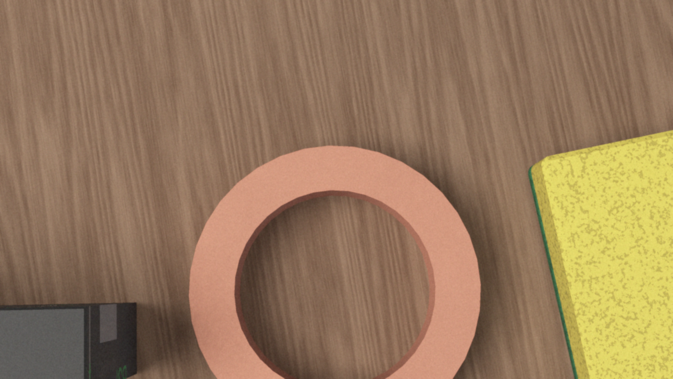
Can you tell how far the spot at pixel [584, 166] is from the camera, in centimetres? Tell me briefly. Roughly 39.5 centimeters from the viewpoint.
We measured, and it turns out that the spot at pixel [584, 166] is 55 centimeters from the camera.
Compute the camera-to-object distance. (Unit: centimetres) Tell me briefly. 55 centimeters.
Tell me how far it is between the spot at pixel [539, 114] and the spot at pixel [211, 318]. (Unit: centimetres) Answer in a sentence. It comes to 21.6 centimeters.
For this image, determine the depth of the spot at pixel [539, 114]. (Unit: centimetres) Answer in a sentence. The camera is 59.6 centimeters from the spot at pixel [539, 114].
